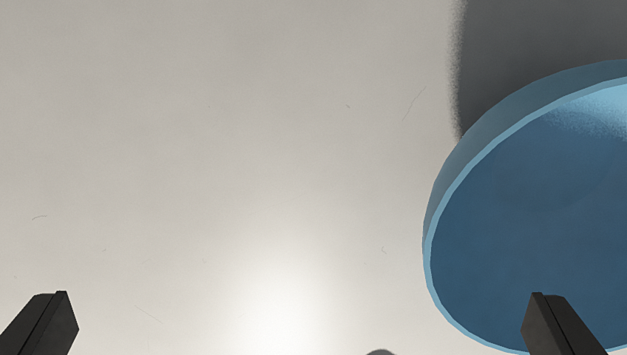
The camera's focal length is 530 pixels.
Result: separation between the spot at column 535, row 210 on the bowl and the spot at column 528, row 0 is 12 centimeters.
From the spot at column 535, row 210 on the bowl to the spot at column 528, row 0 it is 12 centimeters.
